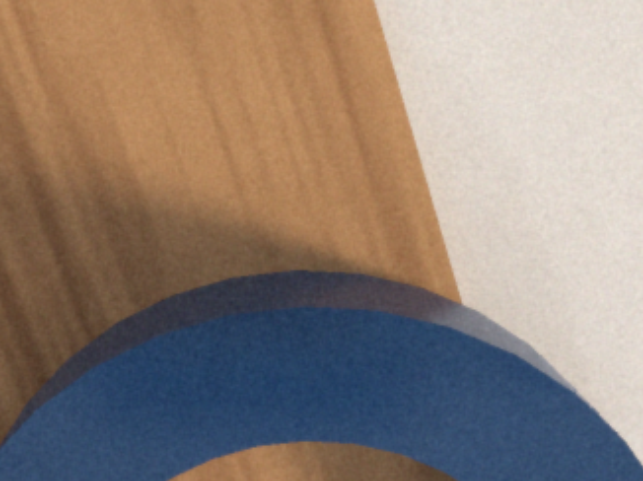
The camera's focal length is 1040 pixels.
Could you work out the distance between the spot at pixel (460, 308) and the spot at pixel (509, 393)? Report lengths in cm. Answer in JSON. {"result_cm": 2.1}
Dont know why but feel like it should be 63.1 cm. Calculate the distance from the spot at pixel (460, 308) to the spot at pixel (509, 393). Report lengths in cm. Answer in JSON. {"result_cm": 2.1}
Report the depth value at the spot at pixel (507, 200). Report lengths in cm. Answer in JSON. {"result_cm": 16.5}
